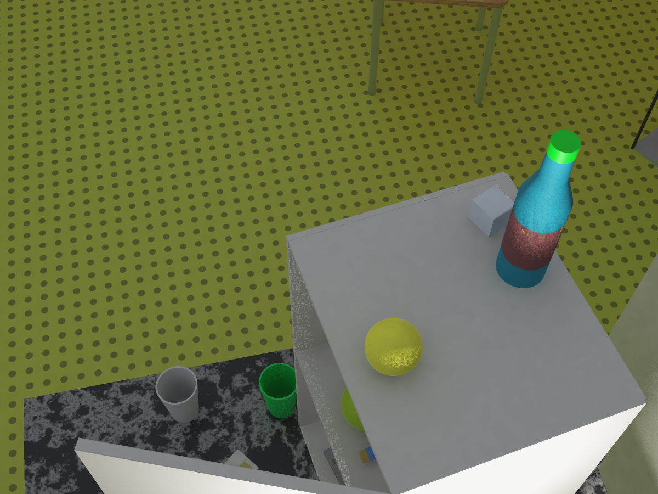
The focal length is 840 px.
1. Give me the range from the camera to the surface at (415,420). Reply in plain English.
Its depth is about 91.1 cm.
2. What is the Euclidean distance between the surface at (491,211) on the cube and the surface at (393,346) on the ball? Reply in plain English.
They're about 23.5 cm apart.
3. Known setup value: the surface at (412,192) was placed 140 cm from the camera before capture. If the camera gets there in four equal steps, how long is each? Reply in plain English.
It works out to 35 cm.
